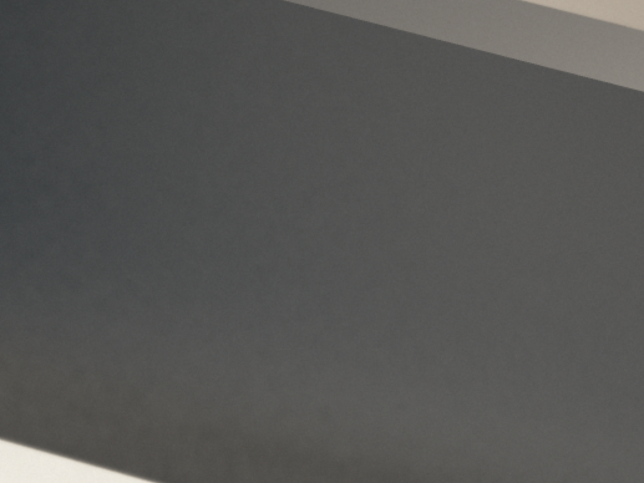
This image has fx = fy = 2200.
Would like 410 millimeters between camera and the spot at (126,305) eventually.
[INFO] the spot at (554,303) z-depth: 282 millimeters
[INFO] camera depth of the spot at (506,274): 278 millimeters
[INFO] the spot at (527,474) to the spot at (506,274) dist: 67 millimeters
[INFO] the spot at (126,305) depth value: 322 millimeters
